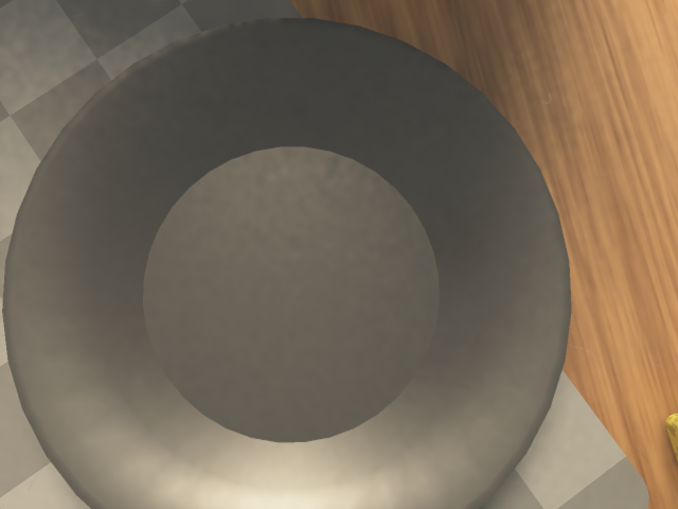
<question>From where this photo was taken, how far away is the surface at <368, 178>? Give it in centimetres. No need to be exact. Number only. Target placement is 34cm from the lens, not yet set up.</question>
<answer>22</answer>
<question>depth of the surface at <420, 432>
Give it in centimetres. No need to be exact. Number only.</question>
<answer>20</answer>
